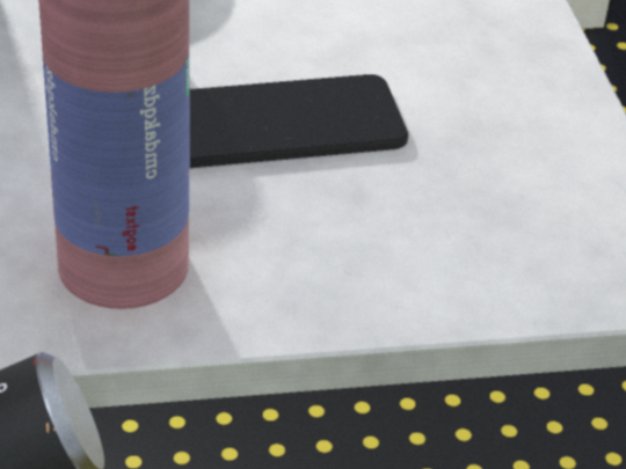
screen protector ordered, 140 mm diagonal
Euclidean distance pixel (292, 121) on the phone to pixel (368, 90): 62 mm
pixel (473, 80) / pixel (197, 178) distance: 216 mm
